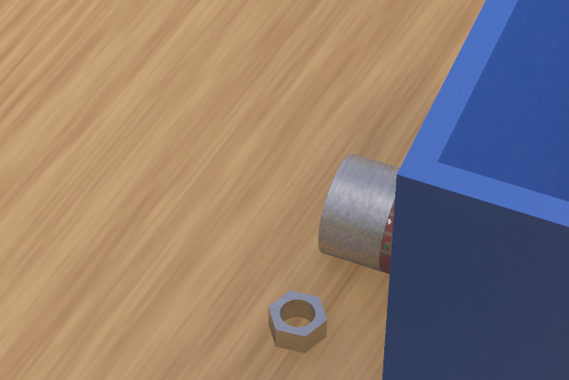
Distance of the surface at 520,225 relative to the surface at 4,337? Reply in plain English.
Around 11.2 in, point to point.

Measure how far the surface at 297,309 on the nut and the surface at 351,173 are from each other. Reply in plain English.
My estimate is 1.4 in.

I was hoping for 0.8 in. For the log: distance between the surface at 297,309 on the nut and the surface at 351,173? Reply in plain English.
I get 1.4 in.

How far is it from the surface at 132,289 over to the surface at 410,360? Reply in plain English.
That's roughly 9.9 in.

